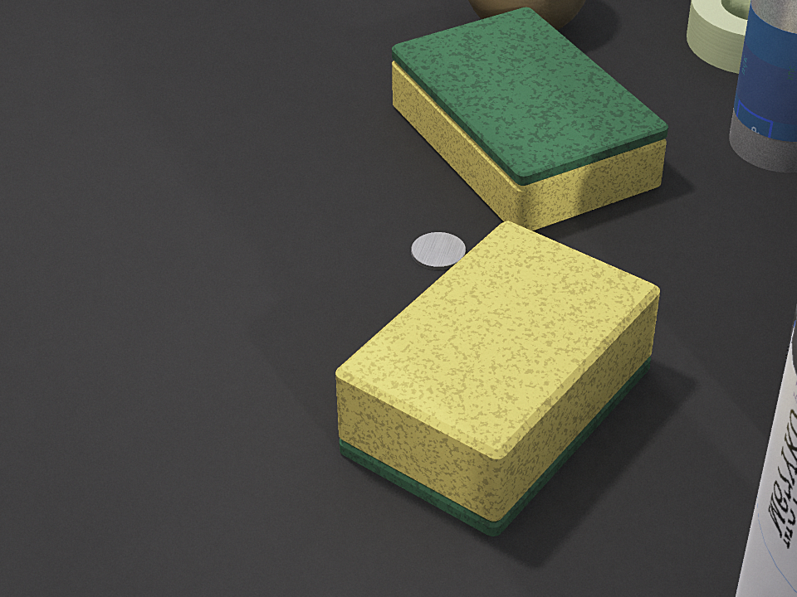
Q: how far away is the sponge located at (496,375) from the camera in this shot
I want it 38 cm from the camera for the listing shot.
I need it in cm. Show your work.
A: Physical size ~ 7.0 cm
Edges: (418, 297), (581, 444)
Size in pixels = sqrt((581 - 418)**2 + (444 - 297)**2) = 219 px
Focal length ~ 1530 px
Distance = focal length * physical size / size in pixels = 1530 * 7.0 / 219 = 48.9 cm
